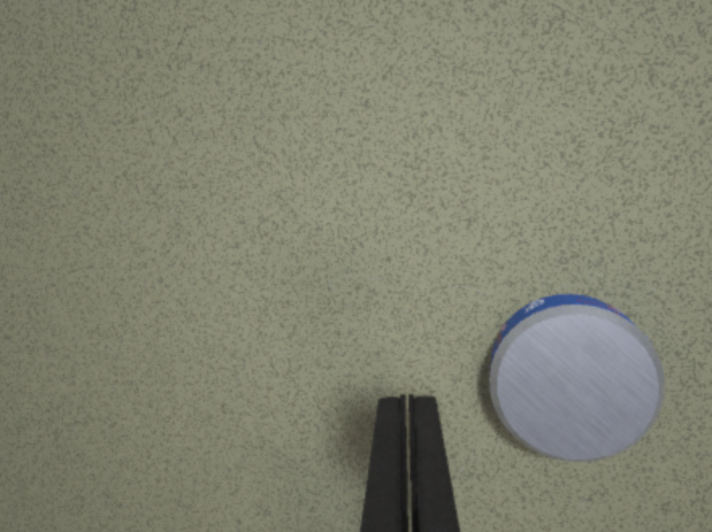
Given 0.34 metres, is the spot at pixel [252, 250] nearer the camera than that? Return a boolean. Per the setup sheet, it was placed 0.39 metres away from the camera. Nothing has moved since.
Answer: False
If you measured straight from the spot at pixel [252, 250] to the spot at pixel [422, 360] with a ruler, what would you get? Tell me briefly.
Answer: It comes to 0.17 metres.
